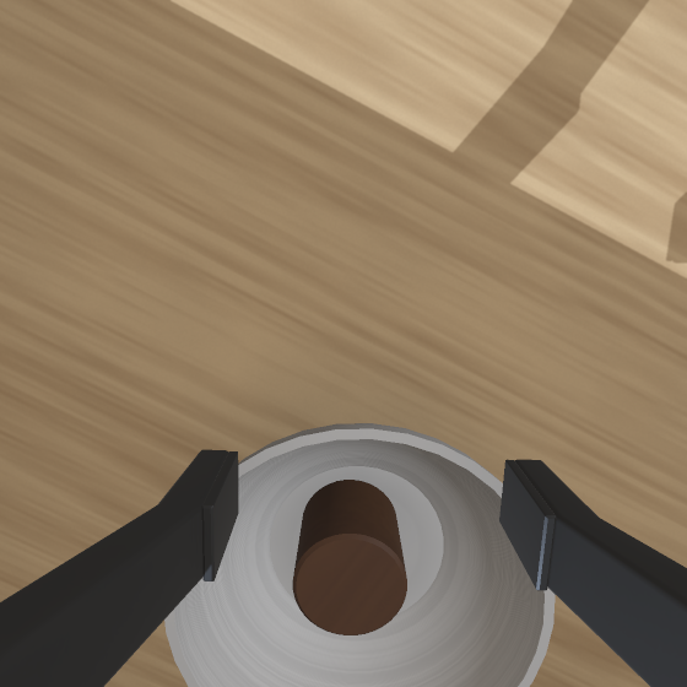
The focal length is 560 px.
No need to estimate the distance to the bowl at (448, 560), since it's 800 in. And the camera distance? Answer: Roughly 7.7 in. The 800 in figure must have the wrong number or unit.
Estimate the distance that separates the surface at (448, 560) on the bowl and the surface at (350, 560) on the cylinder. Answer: 2.1 in
